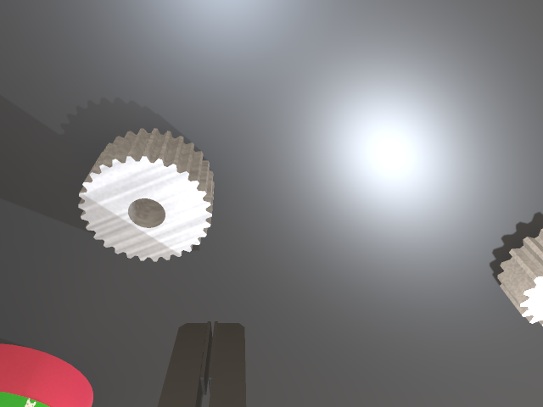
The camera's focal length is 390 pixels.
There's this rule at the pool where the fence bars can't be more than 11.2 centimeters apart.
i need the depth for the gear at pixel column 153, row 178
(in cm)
8
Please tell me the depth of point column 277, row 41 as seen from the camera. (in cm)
8
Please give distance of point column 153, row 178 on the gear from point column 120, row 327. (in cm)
6.7
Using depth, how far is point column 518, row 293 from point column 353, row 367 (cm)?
6.3
